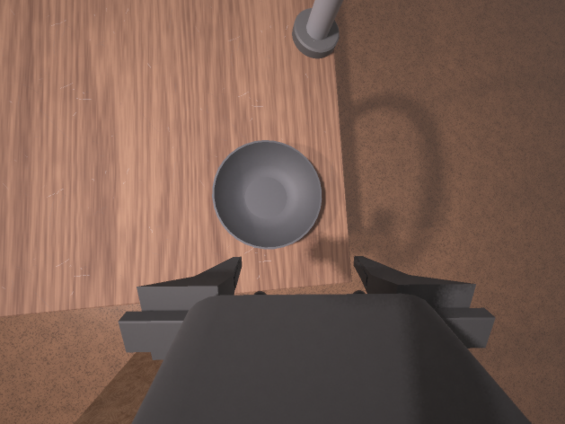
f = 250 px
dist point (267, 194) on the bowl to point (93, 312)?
1.258 meters.
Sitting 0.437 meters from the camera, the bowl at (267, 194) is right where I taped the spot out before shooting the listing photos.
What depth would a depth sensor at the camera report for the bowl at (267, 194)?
0.437 meters.
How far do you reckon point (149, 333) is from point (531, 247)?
2.372 meters.
